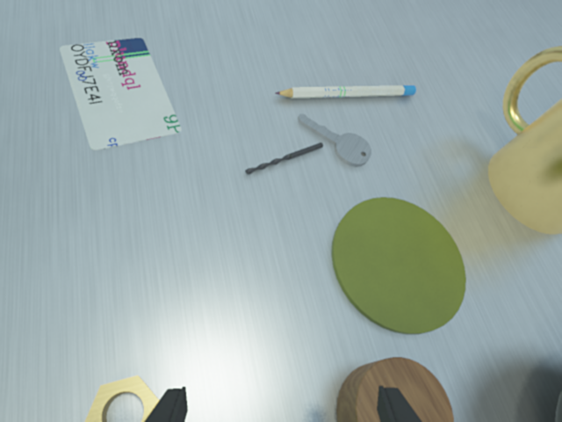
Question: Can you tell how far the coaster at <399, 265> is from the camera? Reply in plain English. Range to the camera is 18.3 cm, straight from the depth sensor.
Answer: 18.3 cm from the camera.

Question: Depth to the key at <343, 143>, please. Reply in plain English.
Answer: It's 21.1 cm away.

